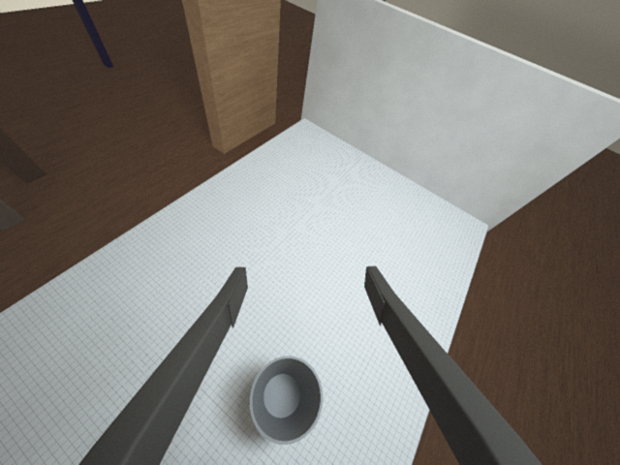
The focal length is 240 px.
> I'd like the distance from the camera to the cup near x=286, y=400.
37 centimeters
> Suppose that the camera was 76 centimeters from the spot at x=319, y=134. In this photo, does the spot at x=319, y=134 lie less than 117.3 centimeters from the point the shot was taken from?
Yes
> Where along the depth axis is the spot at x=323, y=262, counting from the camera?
51.7 centimeters
